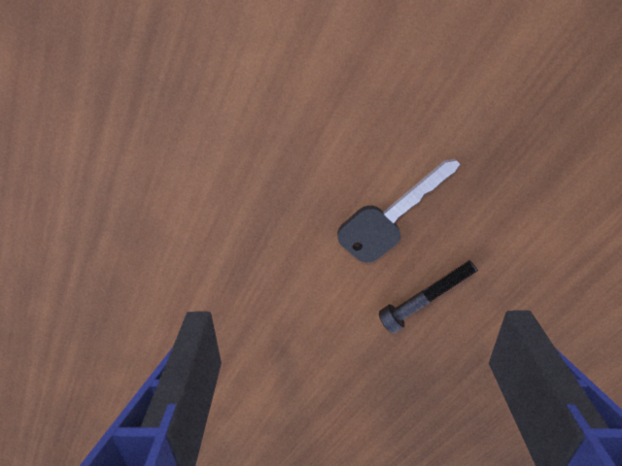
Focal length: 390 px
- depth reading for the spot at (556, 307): 17.3 cm.
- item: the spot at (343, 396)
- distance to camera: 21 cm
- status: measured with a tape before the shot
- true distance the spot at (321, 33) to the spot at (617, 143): 11.1 cm.
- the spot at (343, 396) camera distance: 21 cm.
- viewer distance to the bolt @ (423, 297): 16.4 cm.
